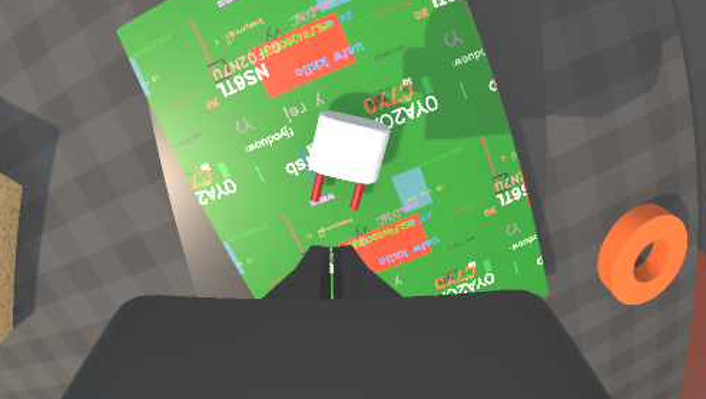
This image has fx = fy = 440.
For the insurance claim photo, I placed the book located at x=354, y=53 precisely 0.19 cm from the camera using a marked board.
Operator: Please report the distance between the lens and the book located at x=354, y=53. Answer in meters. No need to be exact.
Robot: I think there's been a mix-up: it looks like 0.19 m, not 0.19 cm.
